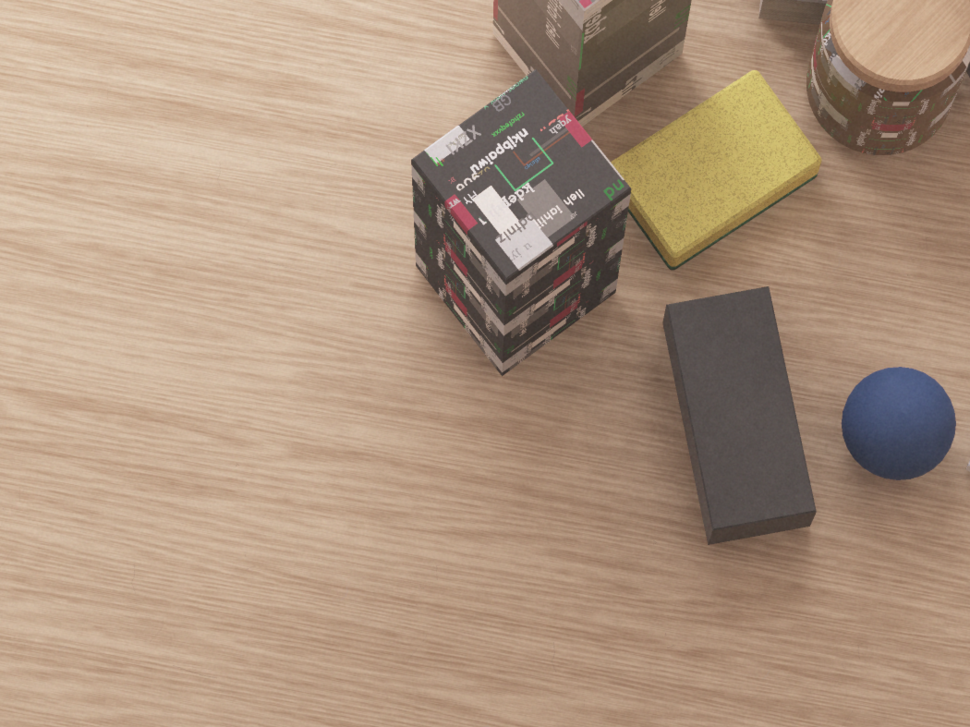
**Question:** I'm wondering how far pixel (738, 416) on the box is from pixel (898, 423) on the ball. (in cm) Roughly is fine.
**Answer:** 8 centimetres.

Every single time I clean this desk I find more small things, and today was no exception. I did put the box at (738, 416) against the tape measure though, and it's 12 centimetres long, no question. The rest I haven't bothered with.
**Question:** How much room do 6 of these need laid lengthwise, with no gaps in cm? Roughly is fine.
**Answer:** 72 centimetres.

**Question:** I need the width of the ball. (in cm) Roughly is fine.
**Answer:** 6 centimetres.

